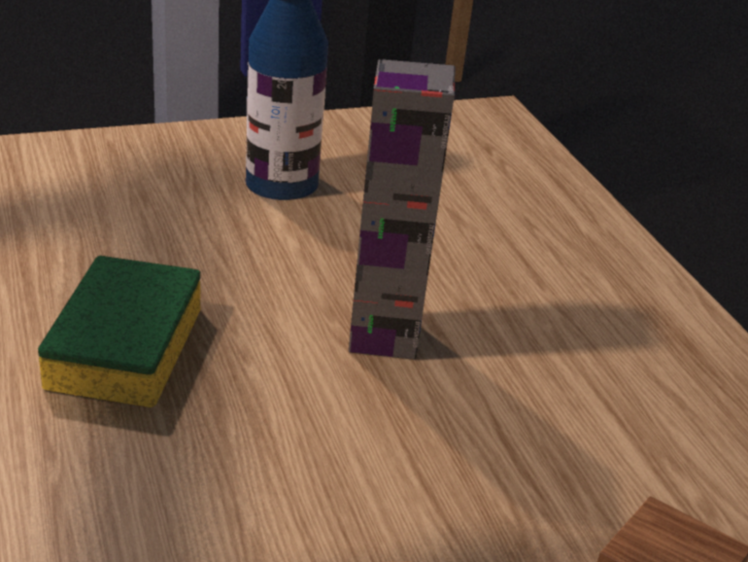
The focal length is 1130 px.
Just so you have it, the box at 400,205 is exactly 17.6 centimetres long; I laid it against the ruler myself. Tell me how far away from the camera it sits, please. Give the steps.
Real span = 17.6 cm, as given
Opposite edges: (387, 356), (417, 62)
Span in the image = √((417 − 387)² + (356 − 62)²) = 296 px
Depth = focal length × real span ÷ span in the image = 1130 × 17.6 ÷ 296 = 67.2 cm
